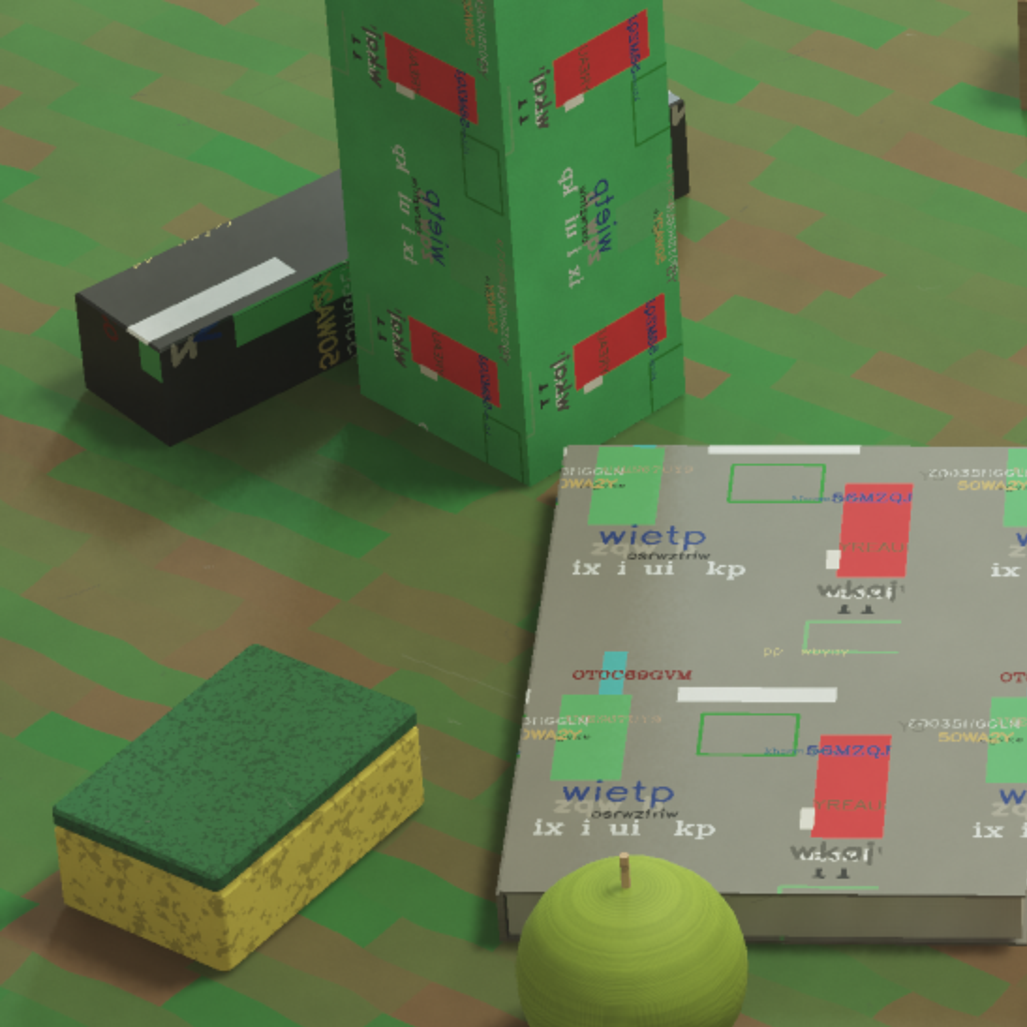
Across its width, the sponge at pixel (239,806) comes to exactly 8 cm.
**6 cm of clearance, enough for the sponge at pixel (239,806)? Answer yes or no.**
no

